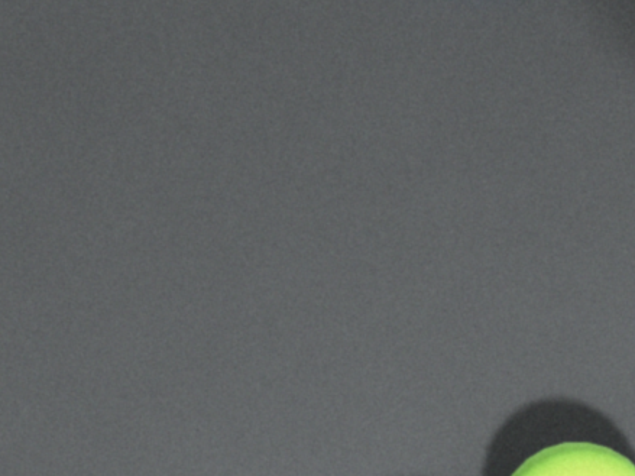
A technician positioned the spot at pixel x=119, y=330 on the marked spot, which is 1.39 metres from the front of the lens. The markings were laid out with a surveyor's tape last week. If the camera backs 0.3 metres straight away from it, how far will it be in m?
1.69

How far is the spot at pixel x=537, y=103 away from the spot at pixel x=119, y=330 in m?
0.27

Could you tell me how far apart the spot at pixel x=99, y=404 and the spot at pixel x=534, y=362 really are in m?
0.24

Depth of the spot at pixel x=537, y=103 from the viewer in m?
1.41

